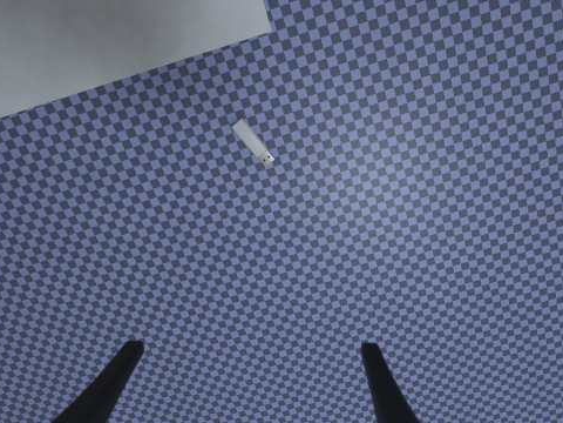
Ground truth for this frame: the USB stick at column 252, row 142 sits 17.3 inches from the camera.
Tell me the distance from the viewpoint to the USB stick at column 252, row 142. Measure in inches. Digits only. 17.3
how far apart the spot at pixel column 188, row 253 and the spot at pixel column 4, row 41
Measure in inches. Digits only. 12.4
